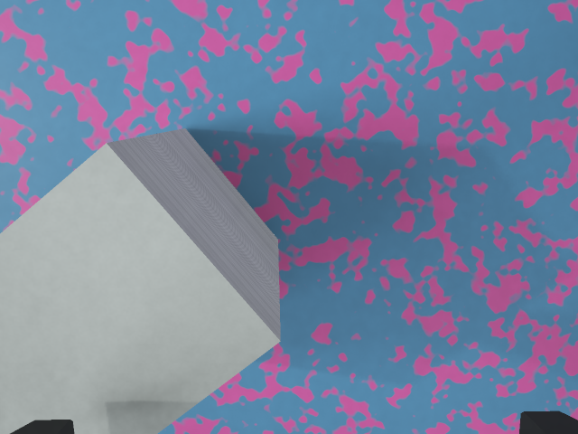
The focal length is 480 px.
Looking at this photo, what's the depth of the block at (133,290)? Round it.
10cm
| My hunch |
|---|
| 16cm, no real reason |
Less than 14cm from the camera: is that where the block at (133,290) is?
yes
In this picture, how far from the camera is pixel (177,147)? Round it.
15cm
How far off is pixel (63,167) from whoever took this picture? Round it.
18cm
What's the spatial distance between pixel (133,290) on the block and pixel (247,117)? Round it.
10cm
